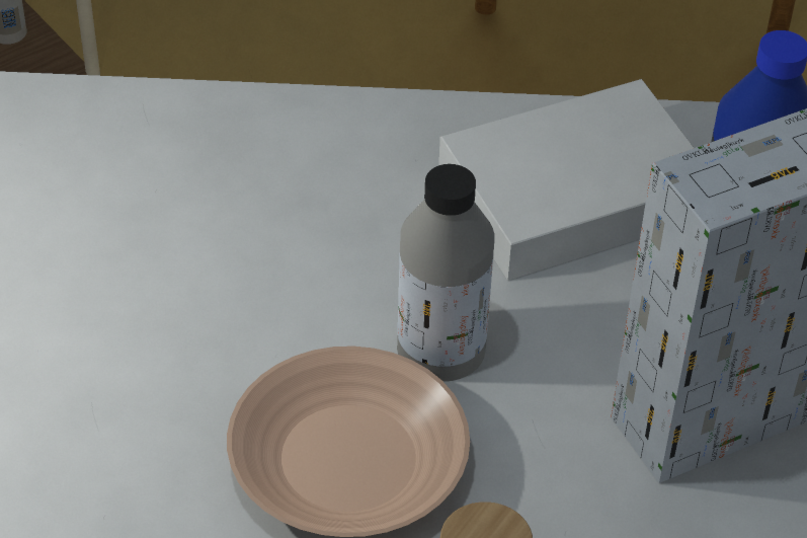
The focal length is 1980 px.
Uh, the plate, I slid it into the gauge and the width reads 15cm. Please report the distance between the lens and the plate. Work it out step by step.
Real size = 15.0 cm (as stated)
Edge pixels: (227, 441), (469, 441)
Size in the image = 469 - 227 = 242 px
Depth = focal length × real size / size in the image = 1980 × 15.0 / 242 = 122.7 cm
